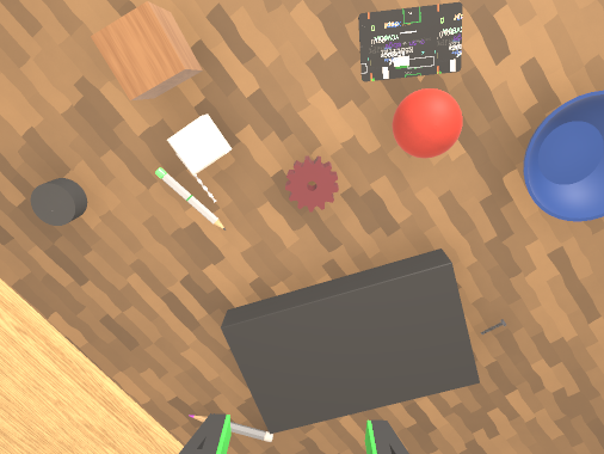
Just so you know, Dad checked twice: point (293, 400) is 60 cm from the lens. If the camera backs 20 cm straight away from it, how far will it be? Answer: 80 cm.
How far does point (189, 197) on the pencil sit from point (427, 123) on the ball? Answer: 30.8 cm.
